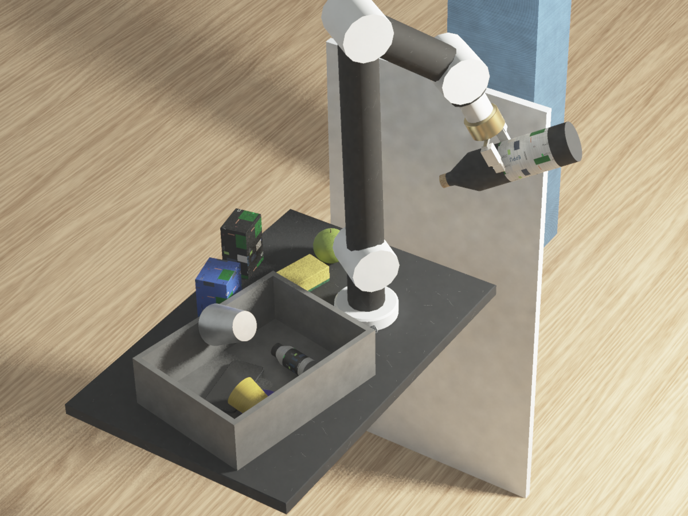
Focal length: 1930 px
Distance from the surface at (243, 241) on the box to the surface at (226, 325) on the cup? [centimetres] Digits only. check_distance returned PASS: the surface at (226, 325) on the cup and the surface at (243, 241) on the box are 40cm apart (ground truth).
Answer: 40
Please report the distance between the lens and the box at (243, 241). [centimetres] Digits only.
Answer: 483
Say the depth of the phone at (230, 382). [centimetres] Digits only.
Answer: 455
